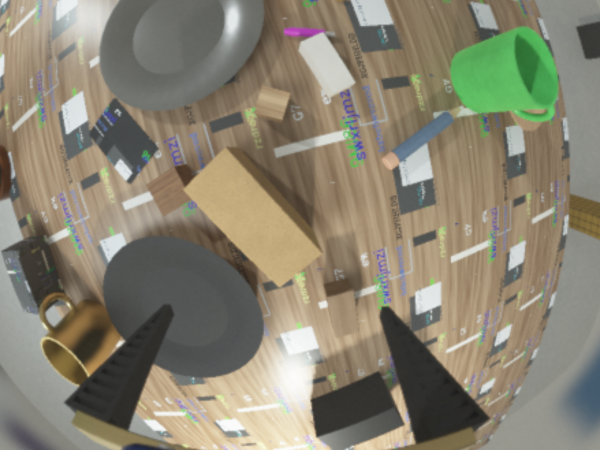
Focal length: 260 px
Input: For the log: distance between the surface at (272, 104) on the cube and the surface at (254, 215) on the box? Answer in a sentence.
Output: Going straight from the surface at (272, 104) on the cube to the surface at (254, 215) on the box covers 3.8 inches.
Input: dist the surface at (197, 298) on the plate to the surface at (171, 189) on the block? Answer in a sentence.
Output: The straight-line distance between the surface at (197, 298) on the plate and the surface at (171, 189) on the block is 5.3 inches.
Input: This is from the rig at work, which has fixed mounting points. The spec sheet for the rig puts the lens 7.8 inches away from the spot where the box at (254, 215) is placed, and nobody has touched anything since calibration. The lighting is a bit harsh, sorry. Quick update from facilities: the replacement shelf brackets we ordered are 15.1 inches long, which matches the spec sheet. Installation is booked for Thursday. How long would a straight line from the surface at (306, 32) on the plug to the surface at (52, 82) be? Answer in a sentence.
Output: Going straight from the surface at (306, 32) on the plug to the surface at (52, 82) covers 12.7 inches.
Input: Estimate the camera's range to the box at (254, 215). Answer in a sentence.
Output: The box at (254, 215) has a depth from the camera of 7.8 inches.
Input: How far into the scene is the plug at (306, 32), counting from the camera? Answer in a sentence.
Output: Relative to the camera, the plug at (306, 32) sits at a depth of 8.1 inches.
